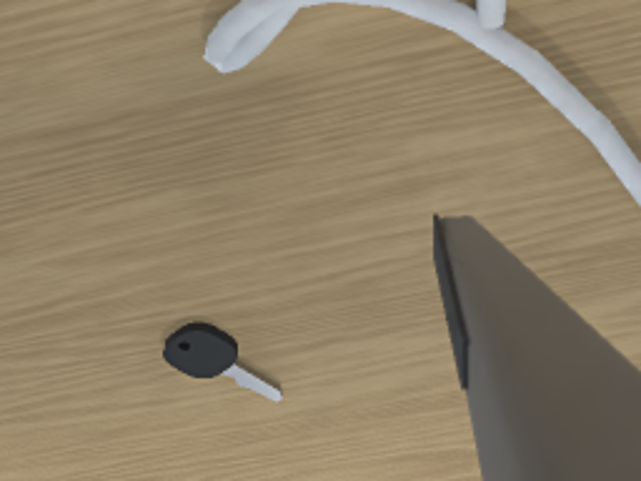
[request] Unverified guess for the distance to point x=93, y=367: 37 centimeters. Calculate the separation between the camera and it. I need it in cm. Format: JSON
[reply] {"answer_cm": 30.9}
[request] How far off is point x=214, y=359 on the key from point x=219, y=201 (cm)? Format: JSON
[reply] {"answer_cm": 6.5}
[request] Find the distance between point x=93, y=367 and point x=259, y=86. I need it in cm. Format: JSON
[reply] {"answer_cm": 12.7}
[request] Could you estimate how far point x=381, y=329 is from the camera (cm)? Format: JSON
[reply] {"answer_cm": 29.4}
